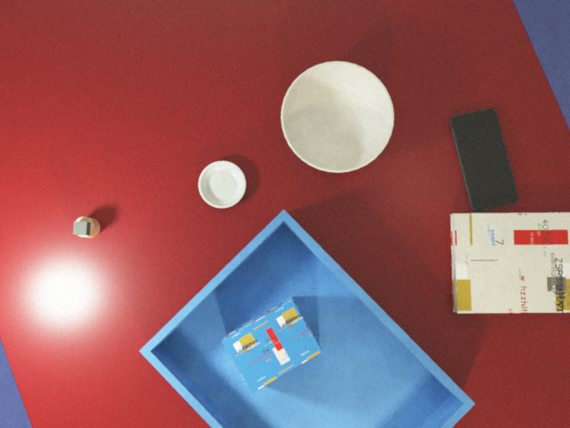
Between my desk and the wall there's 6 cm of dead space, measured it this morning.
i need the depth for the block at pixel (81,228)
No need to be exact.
About 103 cm.
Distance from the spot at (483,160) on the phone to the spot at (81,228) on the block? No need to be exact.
About 64 cm.
